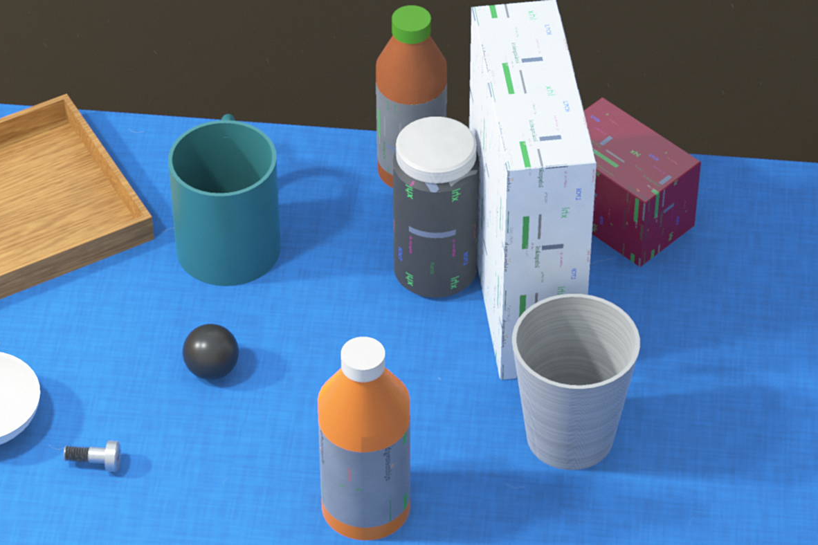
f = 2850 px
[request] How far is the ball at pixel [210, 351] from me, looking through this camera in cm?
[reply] Around 213 cm.
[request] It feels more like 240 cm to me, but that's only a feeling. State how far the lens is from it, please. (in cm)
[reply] Around 213 cm.
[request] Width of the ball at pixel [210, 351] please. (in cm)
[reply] Around 4 cm.
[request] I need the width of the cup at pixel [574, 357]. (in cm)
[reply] Around 8 cm.
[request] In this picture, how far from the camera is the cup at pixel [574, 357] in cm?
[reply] Around 210 cm.
